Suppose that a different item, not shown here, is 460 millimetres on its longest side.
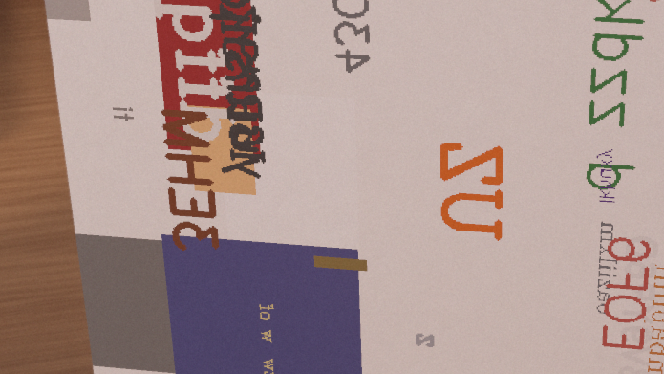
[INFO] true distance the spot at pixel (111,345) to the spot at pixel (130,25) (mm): 55
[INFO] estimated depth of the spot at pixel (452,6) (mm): 211
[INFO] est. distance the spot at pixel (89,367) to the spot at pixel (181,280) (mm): 110
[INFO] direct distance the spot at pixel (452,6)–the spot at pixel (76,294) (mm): 183
